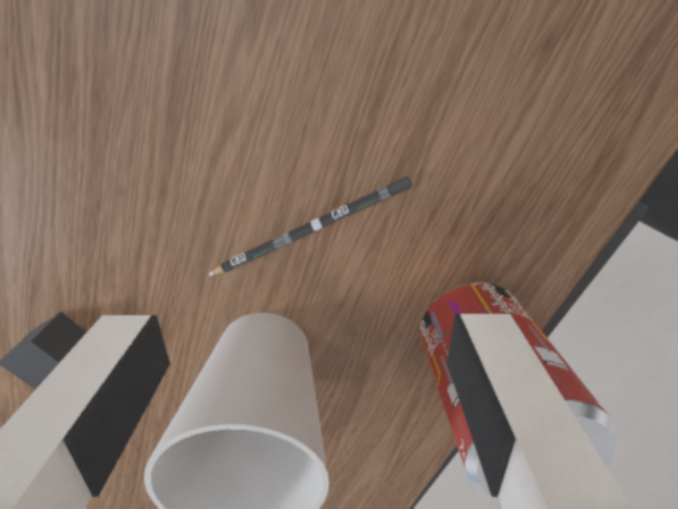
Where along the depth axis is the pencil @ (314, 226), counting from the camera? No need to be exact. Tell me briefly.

Depth: 24 centimeters.

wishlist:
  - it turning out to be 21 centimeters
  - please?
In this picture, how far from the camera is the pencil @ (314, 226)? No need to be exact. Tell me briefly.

24 centimeters.

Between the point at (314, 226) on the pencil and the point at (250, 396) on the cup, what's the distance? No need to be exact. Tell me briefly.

Just about 10 centimeters.

